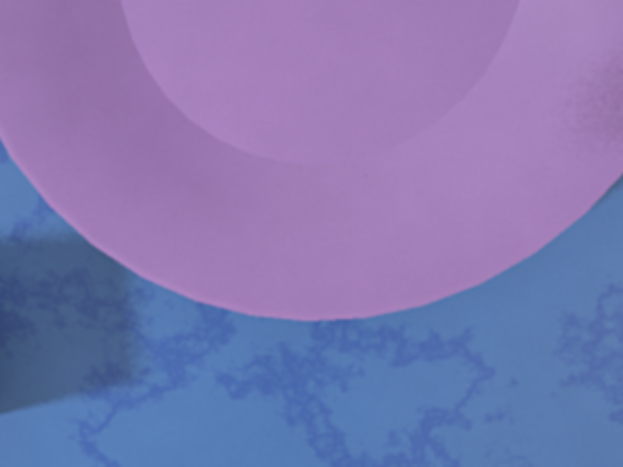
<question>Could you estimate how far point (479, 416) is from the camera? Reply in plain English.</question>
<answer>It's roughly 0.315 metres from the lens.</answer>
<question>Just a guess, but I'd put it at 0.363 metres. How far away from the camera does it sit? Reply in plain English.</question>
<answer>Approximately 0.315 metres.</answer>
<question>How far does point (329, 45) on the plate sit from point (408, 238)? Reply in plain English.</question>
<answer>I'd say 0.06 metres.</answer>
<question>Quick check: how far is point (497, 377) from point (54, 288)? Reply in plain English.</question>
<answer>0.149 metres or so.</answer>
